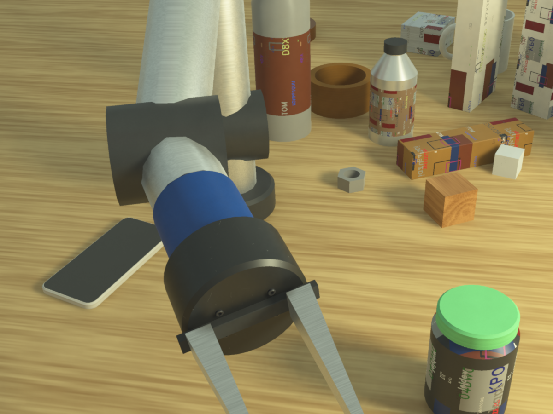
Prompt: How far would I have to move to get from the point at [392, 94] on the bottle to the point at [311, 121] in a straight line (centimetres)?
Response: 15.3 centimetres

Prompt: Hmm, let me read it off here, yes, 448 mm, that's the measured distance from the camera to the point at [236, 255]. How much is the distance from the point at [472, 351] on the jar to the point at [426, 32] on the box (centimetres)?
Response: 85.9 centimetres

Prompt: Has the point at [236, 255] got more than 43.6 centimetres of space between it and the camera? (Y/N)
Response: Y

